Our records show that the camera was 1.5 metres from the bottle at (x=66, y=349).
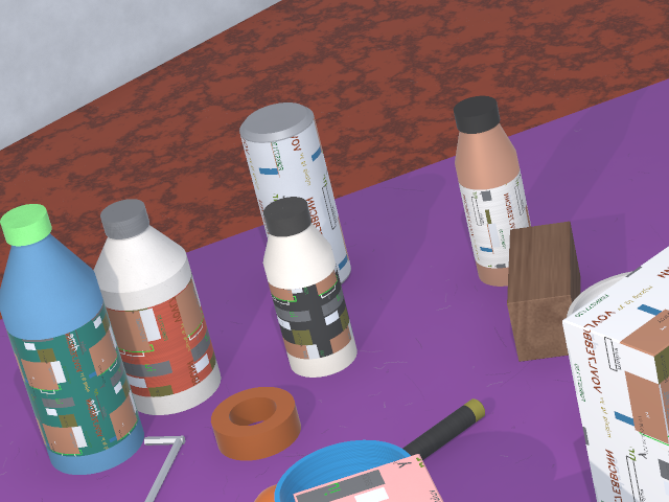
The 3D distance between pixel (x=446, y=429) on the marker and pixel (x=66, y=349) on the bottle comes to 0.25 metres.
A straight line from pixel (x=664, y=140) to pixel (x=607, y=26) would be 2.23 metres long.
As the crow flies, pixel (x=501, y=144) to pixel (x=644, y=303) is 0.35 metres.
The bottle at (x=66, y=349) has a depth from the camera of 1.5 metres.
